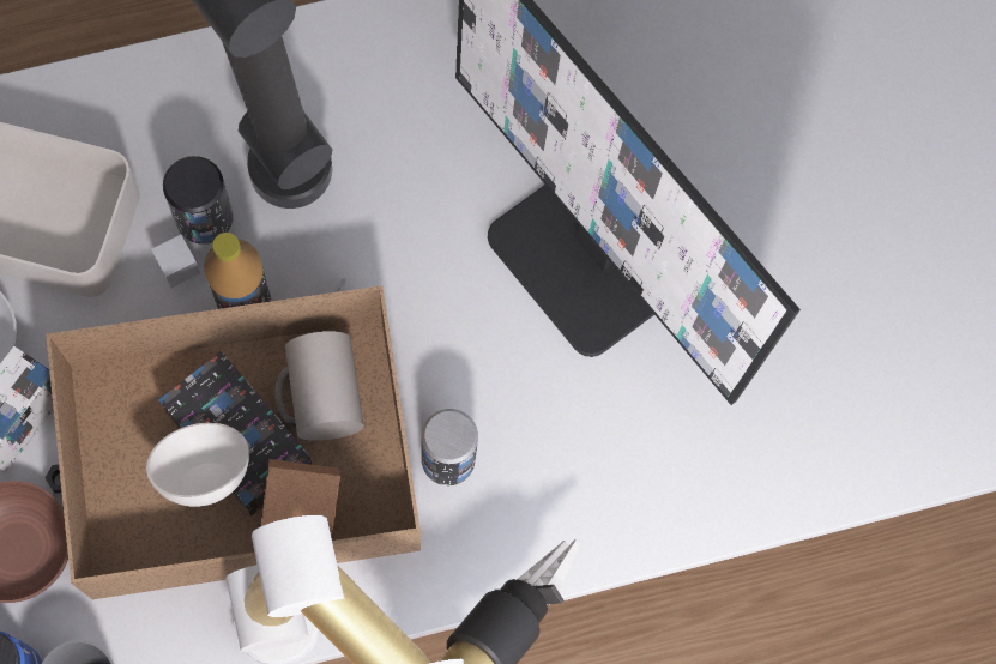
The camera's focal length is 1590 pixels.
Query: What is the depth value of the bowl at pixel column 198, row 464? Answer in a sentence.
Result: The distance between the lens and the bowl at pixel column 198, row 464 is 1.89 meters.
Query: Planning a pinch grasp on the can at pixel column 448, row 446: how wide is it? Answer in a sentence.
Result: The true width of the can at pixel column 448, row 446 is 0.06 meters.
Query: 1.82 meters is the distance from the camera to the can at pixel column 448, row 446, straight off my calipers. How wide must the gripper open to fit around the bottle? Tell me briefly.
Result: For the bottle, the width is 0.06 meters.
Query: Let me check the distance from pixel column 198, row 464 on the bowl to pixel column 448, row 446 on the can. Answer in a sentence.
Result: The vector from pixel column 198, row 464 on the bowl to pixel column 448, row 446 on the can has a length of 0.3 meters.
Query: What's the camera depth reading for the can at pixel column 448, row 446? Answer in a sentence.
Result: The depth of the can at pixel column 448, row 446 is 1.82 meters.
